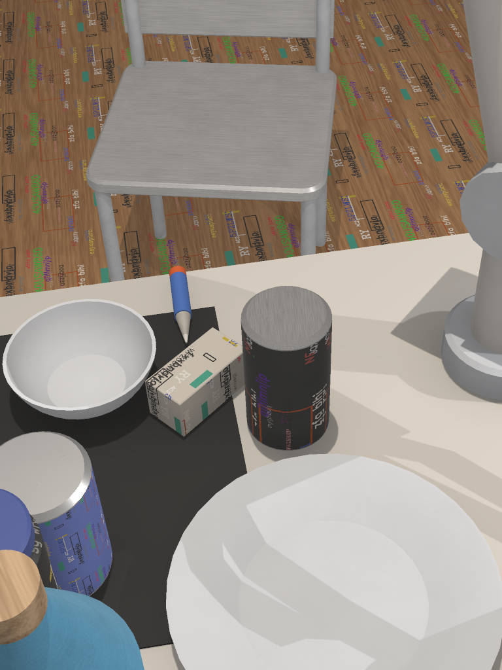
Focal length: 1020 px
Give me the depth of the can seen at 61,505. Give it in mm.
636 mm

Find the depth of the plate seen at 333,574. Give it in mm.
715 mm

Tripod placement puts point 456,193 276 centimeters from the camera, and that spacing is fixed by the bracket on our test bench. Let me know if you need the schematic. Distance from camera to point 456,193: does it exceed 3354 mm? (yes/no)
No

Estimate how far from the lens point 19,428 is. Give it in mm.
904 mm

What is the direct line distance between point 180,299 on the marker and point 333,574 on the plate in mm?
326 mm

